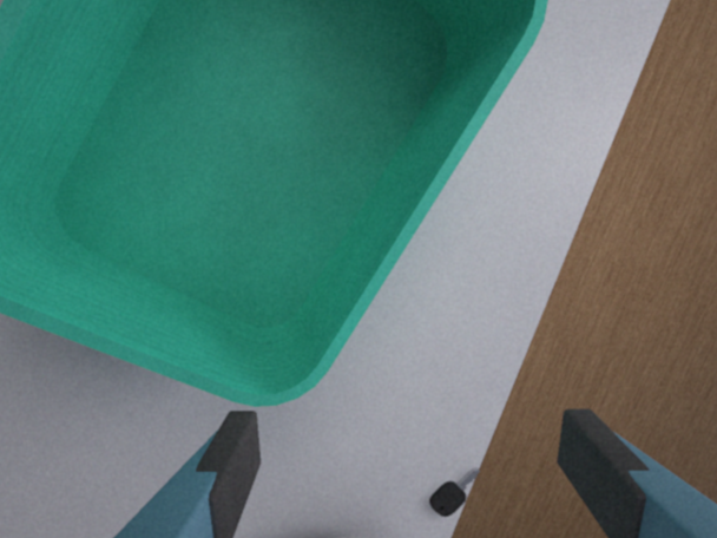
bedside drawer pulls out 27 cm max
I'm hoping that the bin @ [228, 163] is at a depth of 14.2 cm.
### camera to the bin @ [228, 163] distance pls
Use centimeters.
18.6 cm

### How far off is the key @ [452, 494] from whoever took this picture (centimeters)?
27.4 cm

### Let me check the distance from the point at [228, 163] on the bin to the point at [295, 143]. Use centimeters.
3.5 cm

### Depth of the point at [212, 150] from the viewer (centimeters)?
18.3 cm

